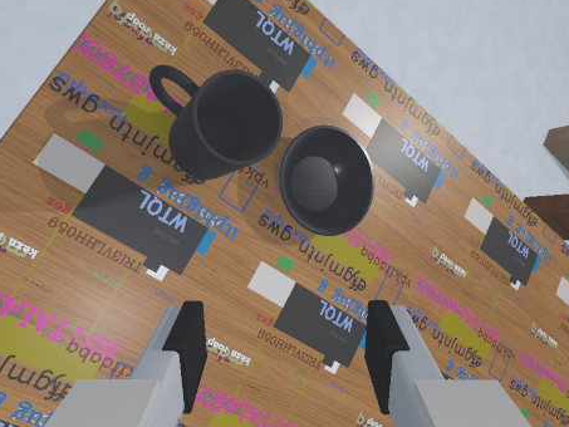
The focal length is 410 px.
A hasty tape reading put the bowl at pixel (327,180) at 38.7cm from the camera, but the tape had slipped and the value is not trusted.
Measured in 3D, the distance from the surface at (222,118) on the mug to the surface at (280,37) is 11.5cm.
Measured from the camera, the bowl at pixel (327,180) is 46.2cm away.
